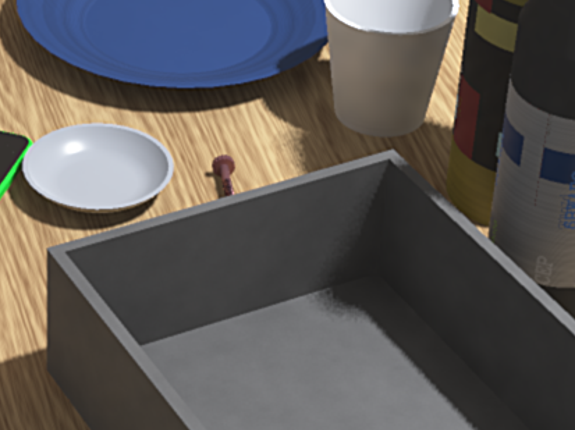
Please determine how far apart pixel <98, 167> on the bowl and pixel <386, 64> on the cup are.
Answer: 0.19 meters
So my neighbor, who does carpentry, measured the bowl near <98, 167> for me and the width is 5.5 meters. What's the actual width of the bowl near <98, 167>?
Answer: That 5.5 meters doesn't fit this picture. I'd estimate 0.09 meters.
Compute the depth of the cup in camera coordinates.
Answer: 1.37 meters
